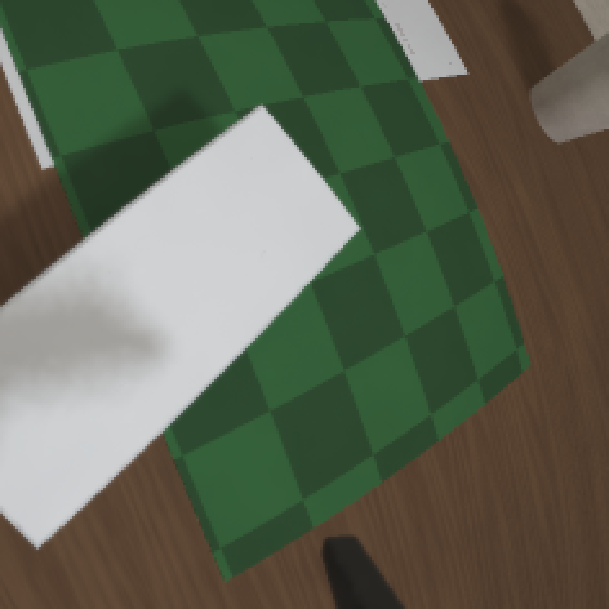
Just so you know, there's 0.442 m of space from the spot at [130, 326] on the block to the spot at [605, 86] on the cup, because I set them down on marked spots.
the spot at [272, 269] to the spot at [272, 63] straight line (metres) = 0.172
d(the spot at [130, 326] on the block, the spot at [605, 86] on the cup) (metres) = 0.442
